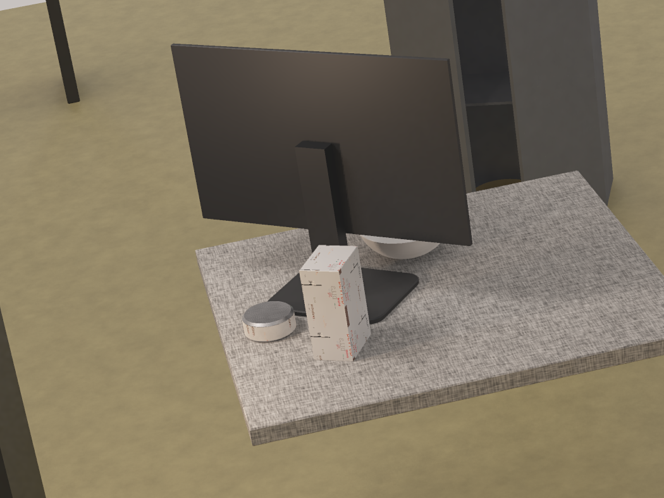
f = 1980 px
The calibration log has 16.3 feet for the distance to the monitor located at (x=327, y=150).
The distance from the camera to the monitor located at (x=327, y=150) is 16.3 feet.
